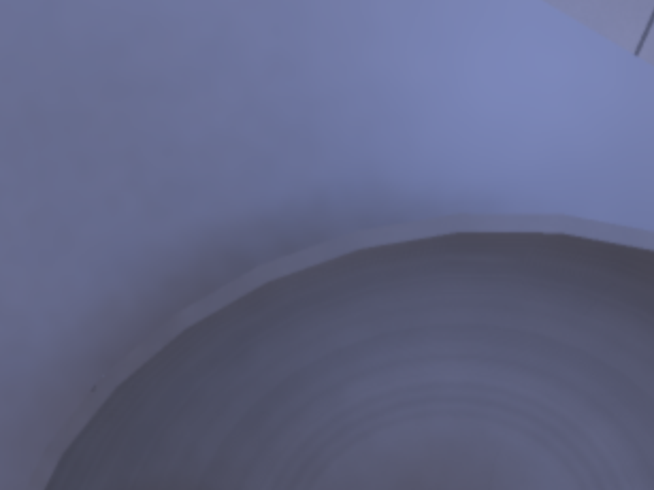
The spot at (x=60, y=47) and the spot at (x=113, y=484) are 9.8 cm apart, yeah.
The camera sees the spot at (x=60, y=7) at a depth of 15.7 cm.
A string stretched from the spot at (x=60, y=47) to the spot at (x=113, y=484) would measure 9.8 cm.
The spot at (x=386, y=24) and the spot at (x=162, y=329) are 8.7 cm apart.
